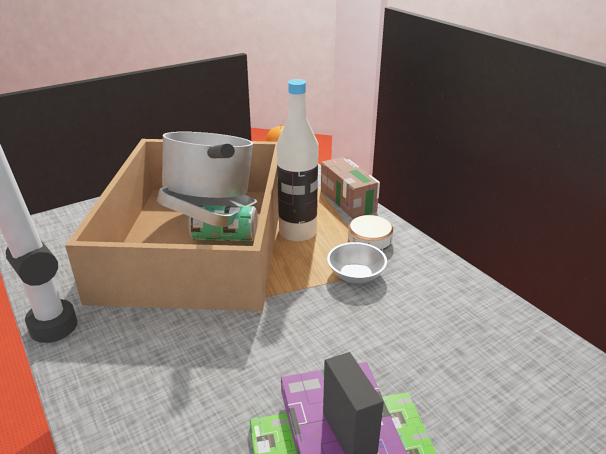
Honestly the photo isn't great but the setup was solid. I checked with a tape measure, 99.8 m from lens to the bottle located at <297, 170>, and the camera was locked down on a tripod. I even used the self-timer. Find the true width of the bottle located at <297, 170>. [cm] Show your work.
99.8 m can't be right, so I'll go by the picture.
Depth ≈ 99.8 cm
Endpoints: (276, 160), (317, 160)
Apparent size = 317 - 276 = 41 px
Focal length ≈ 560 px
Real size = depth * apparent size / focal length = 99.8 * 41 / 560 = 7.3 cm
